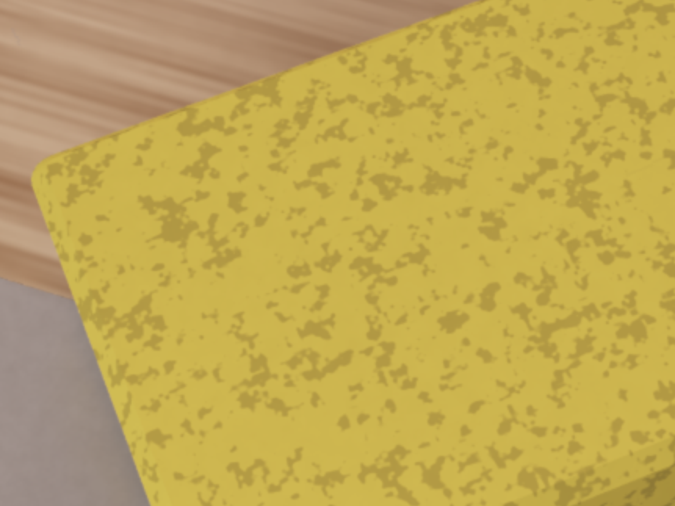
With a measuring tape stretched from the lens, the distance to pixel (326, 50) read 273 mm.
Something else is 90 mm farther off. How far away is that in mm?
363 mm

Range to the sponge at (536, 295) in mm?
222 mm

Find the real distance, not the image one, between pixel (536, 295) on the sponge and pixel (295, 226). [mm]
27 mm

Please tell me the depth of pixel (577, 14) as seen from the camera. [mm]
240 mm

